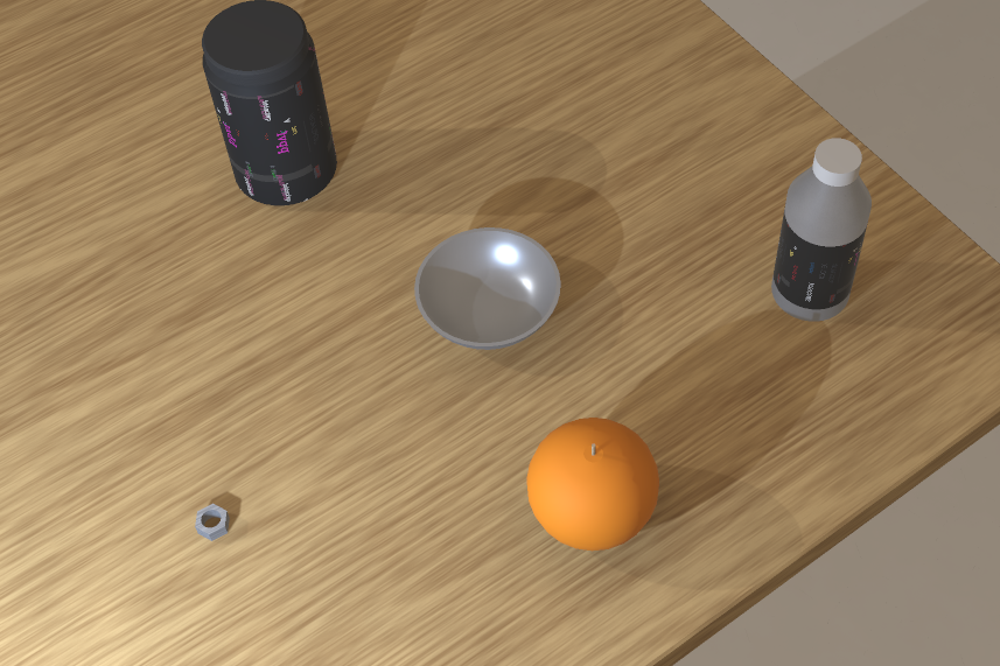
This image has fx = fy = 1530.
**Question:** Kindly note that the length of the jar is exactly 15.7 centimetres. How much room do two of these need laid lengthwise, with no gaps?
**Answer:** 31.4 centimetres.

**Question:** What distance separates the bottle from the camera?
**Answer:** 101.4 centimetres.

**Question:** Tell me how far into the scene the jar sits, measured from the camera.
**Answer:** 106.5 centimetres.

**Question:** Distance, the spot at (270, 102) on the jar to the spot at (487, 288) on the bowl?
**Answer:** 20.3 centimetres.

